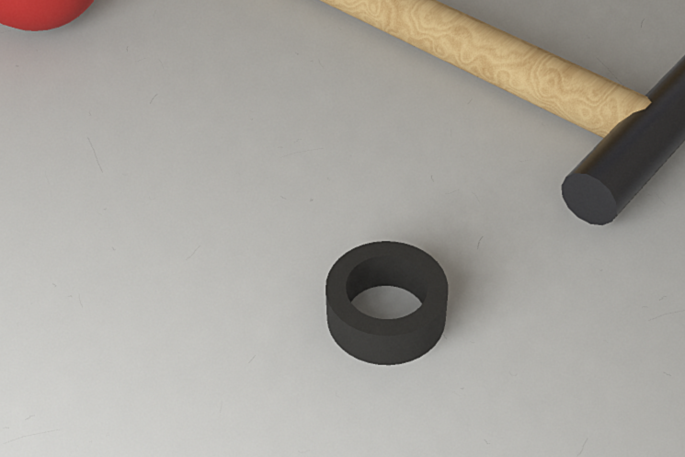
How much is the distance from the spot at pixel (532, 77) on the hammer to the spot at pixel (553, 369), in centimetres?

15.1

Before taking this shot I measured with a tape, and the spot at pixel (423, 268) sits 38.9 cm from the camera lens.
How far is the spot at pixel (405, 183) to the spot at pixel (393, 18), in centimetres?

9.1

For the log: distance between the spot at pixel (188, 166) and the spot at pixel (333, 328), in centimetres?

11

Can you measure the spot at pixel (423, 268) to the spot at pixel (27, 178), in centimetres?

17.6

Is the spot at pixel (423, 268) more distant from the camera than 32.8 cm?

yes

